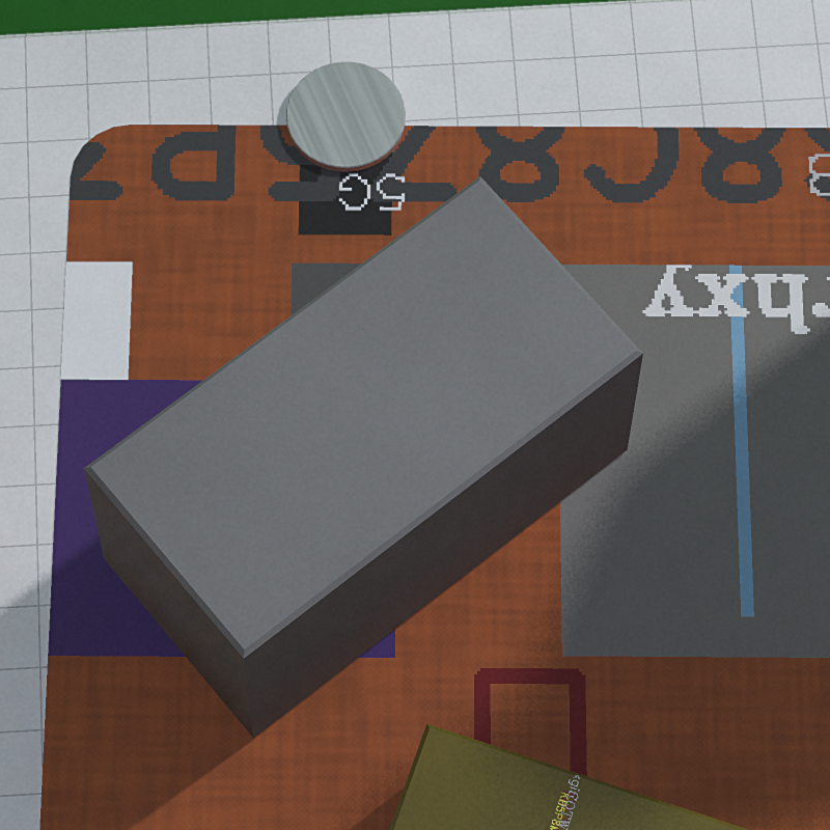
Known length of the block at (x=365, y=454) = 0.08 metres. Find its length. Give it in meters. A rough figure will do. 0.08 metres
